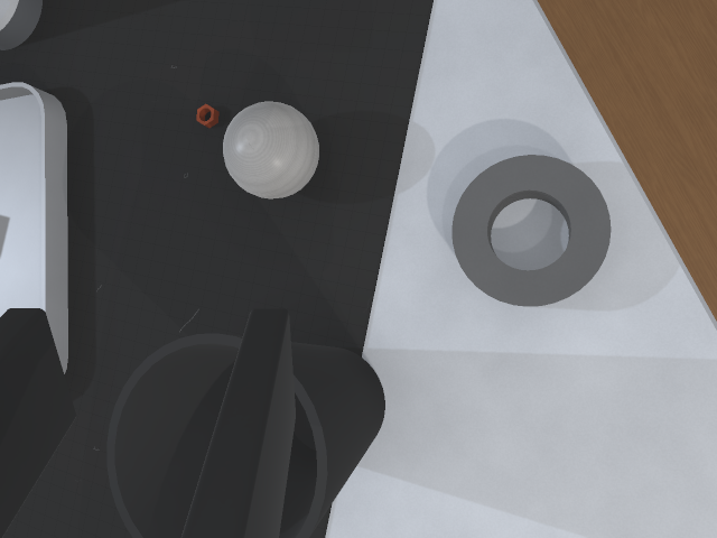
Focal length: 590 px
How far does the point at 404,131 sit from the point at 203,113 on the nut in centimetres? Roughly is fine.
11 centimetres.
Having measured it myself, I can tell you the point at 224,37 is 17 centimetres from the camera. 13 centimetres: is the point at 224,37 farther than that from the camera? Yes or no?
Yes.
